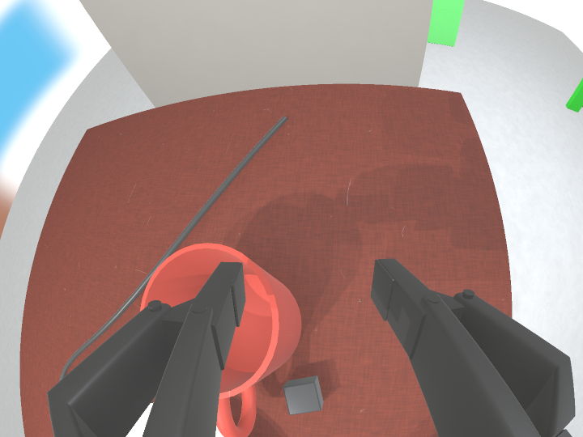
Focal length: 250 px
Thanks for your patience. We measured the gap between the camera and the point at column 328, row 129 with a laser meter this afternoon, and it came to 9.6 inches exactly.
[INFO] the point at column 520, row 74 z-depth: 54.7 inches
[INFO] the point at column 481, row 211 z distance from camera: 7.2 inches
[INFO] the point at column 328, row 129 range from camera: 9.6 inches
